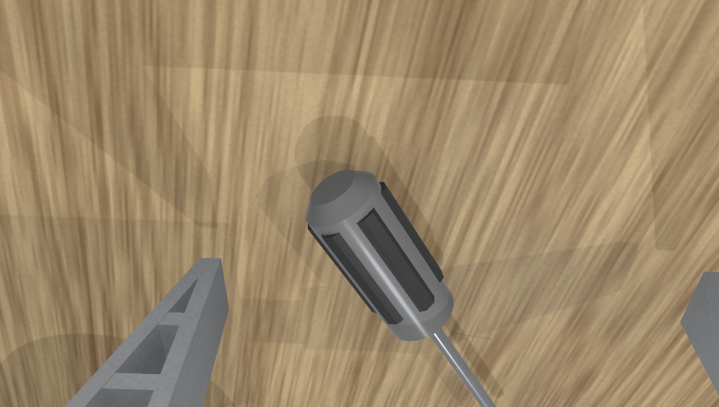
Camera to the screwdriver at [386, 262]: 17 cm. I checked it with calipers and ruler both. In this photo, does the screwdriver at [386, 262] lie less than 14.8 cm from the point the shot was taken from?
No.
